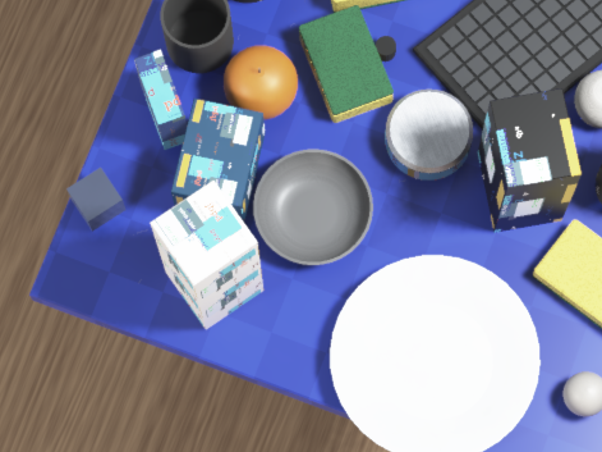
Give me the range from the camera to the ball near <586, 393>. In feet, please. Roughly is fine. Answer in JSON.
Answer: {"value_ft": 7}
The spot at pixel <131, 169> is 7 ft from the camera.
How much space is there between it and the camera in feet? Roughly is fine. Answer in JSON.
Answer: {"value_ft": 7}
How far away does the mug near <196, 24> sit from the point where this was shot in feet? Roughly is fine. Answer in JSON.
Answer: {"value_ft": 7}
